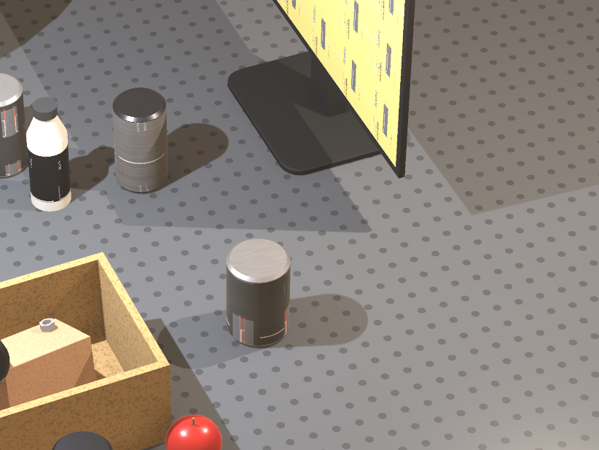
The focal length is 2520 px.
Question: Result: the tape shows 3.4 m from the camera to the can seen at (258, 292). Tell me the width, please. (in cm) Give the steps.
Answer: Distance = 340.0 cm (your figure)
Opposite edges: (226, 292), (289, 292)
Size in pixels = 289 − 226 = 63 px
Physical size = distance × size in pixels ÷ focal length = 340.0 × 63 ÷ 2520 = 8.5 cm
